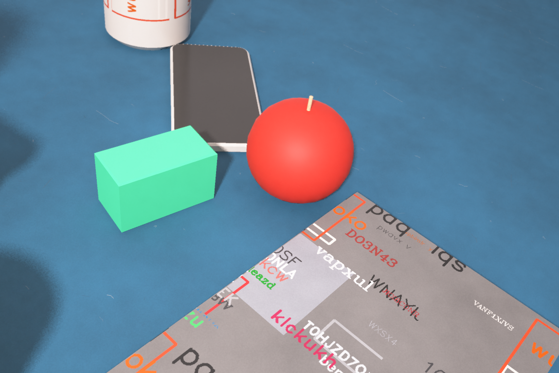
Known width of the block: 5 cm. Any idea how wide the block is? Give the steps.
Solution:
Physical size ≈ 5.0 cm, as given
No estimate is needed, so the answer is 5.0 cm.
